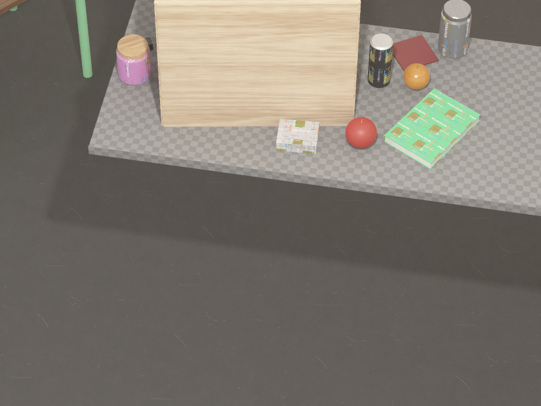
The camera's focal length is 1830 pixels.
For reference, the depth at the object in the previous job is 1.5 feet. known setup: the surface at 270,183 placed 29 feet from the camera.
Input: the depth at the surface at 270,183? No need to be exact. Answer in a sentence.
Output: The distance between the lens and the surface at 270,183 is 29 feet.
